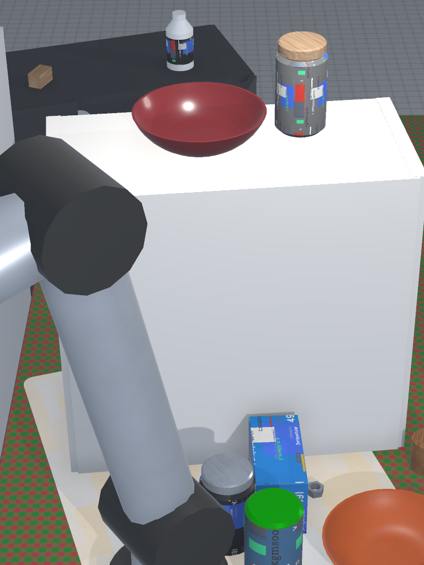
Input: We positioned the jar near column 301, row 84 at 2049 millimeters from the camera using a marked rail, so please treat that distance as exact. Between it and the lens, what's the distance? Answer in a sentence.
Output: The jar near column 301, row 84 sits 2049 millimeters from the camera.
